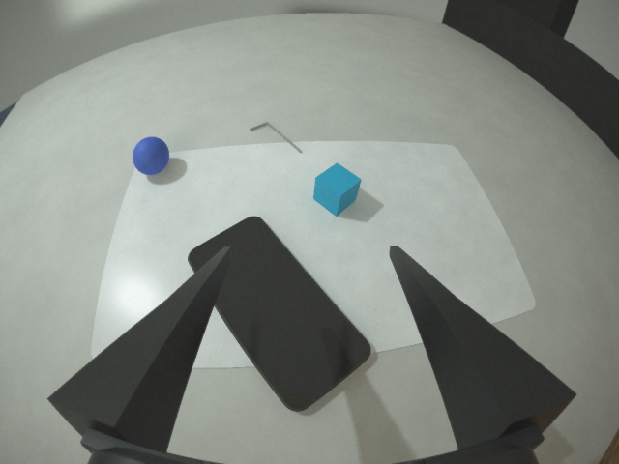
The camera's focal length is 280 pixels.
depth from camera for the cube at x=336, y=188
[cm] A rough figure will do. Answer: 24
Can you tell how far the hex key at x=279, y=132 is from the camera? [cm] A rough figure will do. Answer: 33
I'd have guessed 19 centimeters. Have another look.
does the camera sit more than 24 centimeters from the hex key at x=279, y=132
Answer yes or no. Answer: Yes
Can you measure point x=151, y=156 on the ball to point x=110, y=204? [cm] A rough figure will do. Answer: 7
